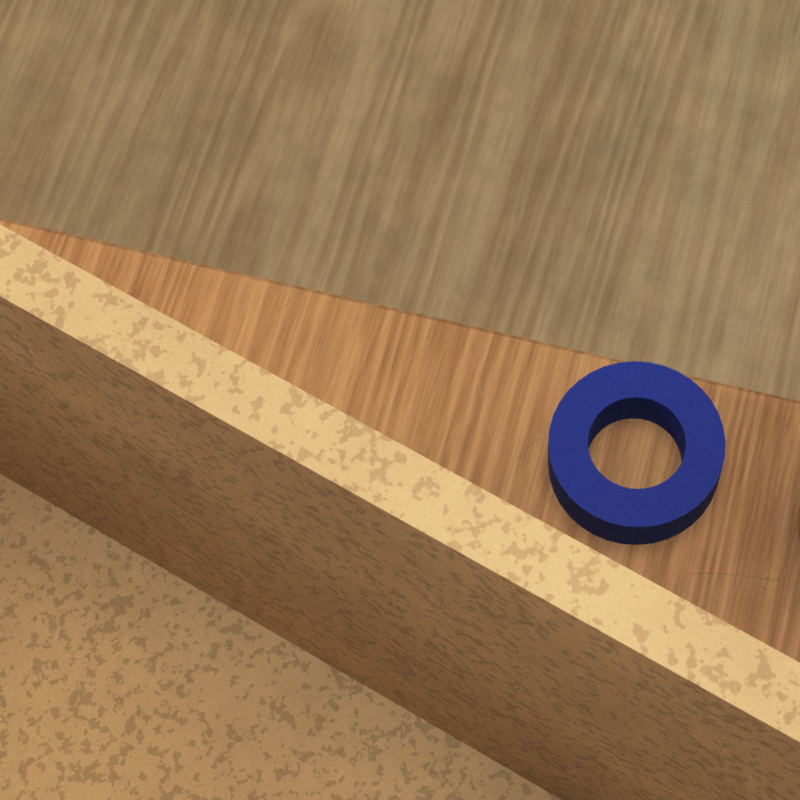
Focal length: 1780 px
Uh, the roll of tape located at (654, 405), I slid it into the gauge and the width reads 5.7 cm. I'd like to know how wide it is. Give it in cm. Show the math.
Physical span = 5.7 cm (given)
Answer: 5.7 cm
